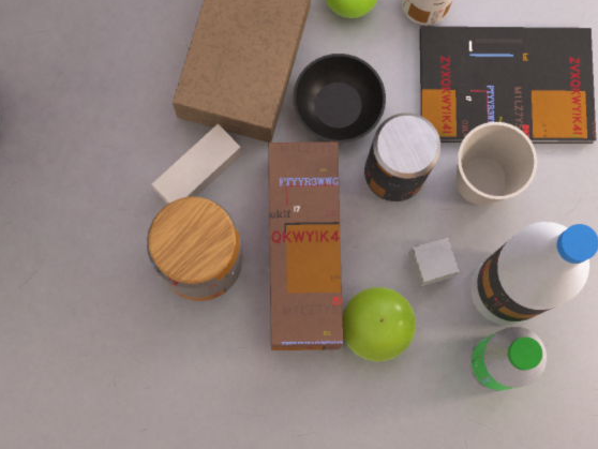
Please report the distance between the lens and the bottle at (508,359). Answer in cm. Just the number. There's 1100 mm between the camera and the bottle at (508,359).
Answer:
110
